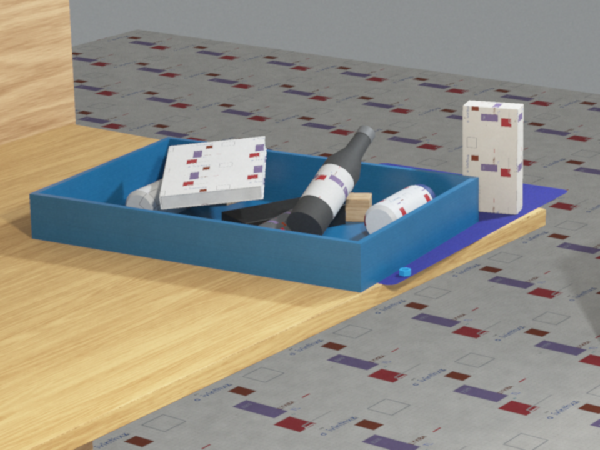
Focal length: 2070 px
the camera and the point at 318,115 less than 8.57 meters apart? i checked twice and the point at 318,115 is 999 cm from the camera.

No.

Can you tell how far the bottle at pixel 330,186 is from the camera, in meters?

Around 4.02 meters.

